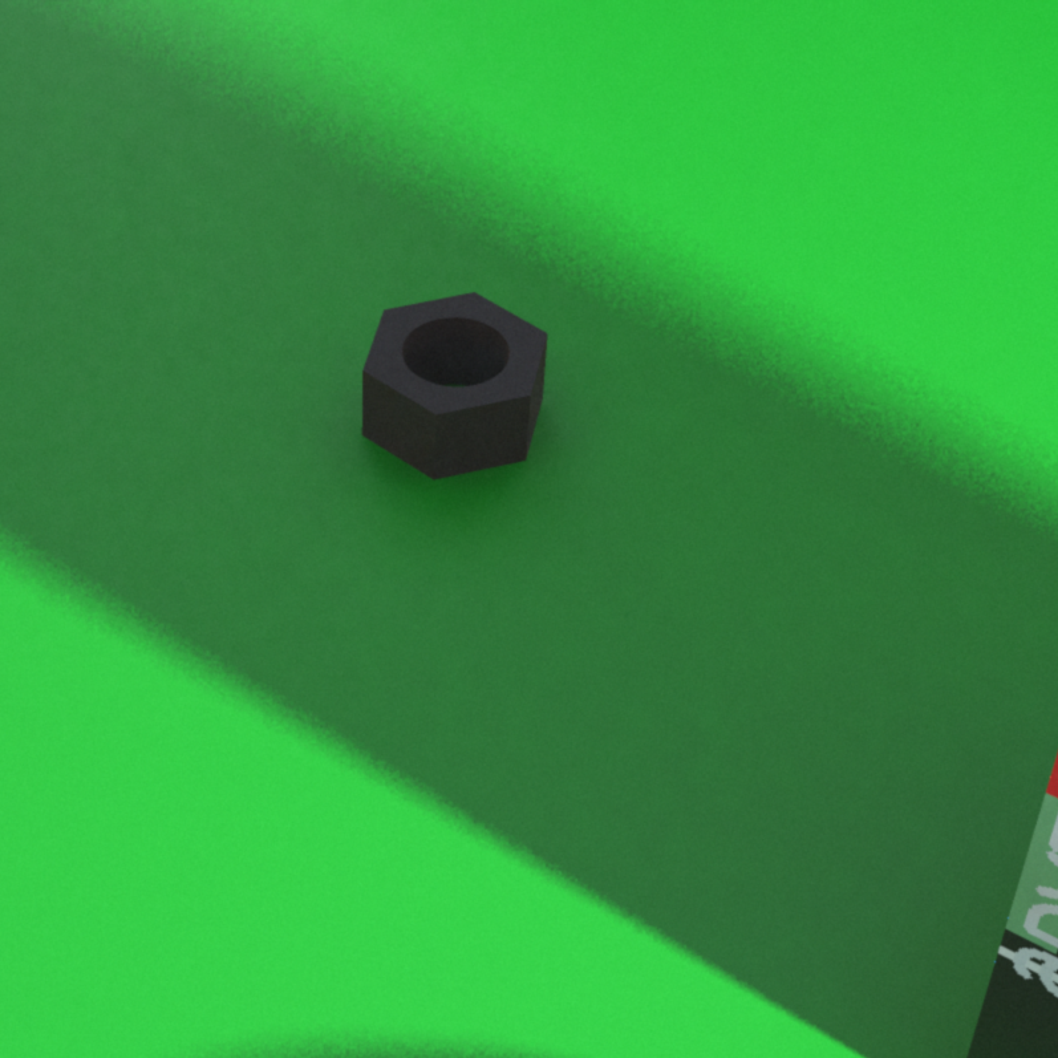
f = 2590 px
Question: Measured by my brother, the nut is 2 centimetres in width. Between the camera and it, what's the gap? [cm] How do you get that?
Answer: True size ≈ 2.0 cm, as given
Edges: (363, 378), (542, 392)
Apparent size = √((542 − 363)² + (392 − 378)²) = 180 px
Depth = focal length × true size ÷ apparent size = 2590 × 2.0 ÷ 180 = 28.8 cm
